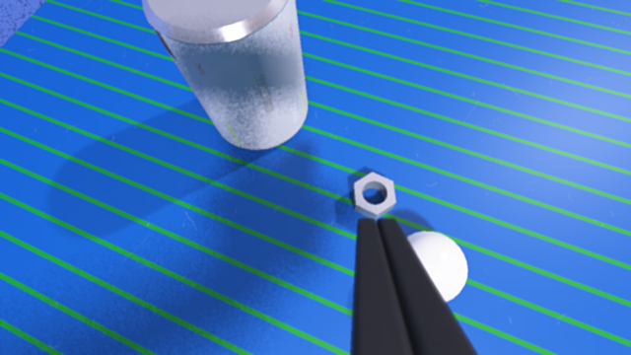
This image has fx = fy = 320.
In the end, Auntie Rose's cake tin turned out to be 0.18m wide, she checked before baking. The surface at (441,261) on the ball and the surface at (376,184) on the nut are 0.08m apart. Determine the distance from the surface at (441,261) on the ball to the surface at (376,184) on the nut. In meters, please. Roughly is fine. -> 0.08m
